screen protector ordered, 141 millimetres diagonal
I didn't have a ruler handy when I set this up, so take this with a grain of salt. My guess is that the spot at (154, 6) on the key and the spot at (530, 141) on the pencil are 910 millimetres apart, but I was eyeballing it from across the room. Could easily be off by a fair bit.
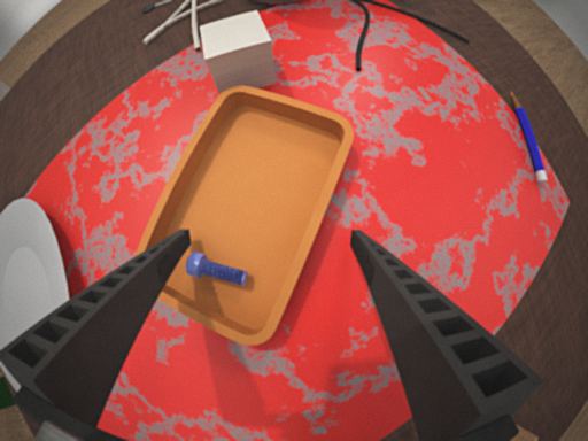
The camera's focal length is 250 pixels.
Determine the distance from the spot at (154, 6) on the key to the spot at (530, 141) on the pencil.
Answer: Roughly 398 millimetres in a straight line.
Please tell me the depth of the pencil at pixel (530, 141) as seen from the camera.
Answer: Around 138 millimetres.
